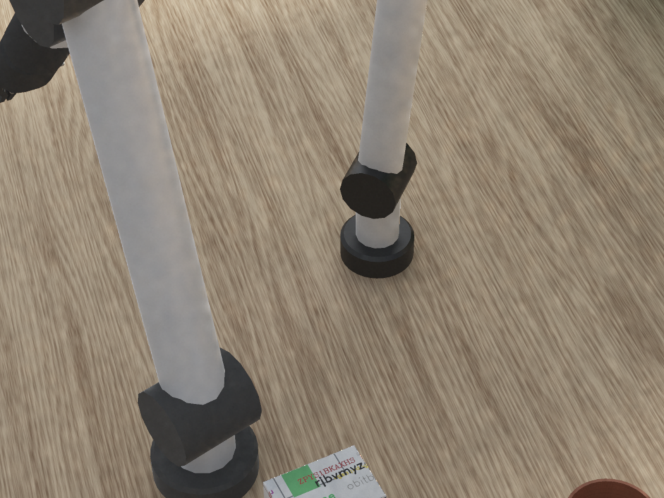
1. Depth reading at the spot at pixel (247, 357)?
1.63 m
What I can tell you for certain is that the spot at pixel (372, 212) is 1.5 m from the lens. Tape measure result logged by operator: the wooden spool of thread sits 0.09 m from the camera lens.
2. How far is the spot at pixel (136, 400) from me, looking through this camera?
1.45 m
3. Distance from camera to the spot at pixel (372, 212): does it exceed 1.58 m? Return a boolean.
false
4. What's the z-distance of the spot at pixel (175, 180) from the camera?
1.18 m
